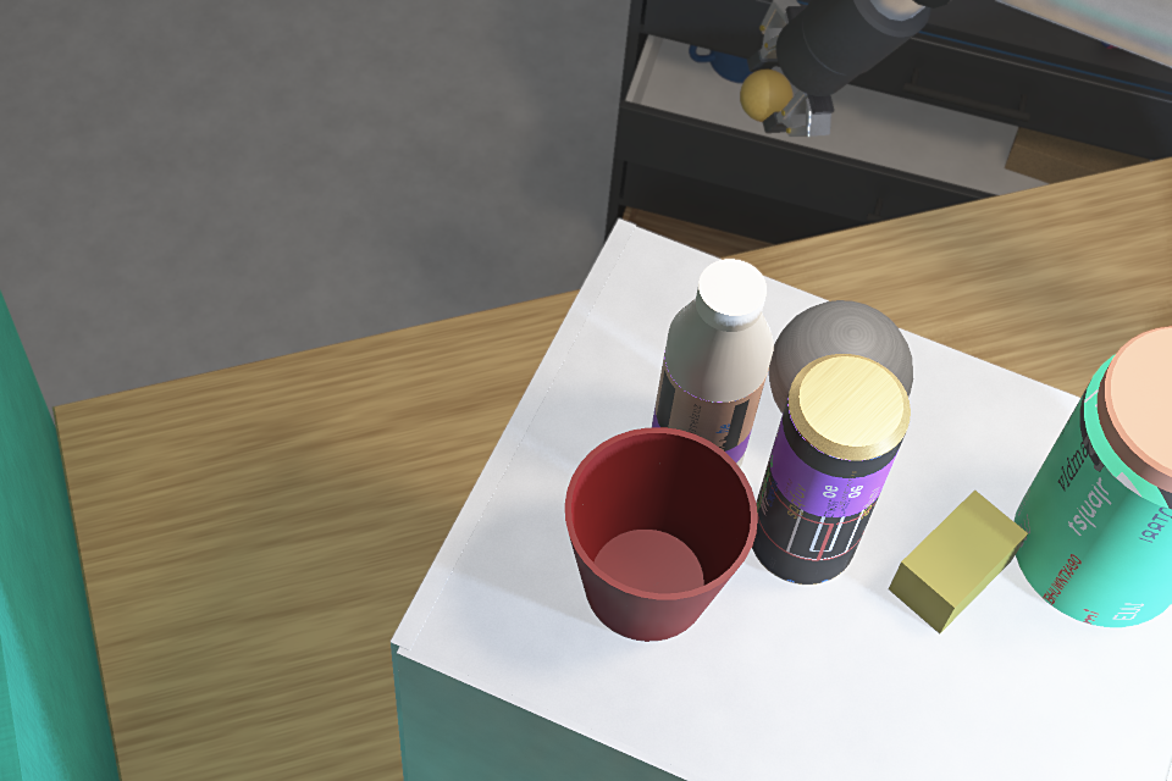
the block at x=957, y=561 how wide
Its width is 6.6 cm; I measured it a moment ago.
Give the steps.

True size ≈ 6.6 cm (from the question)
No estimate is needed, so the answer is 6.6 cm.
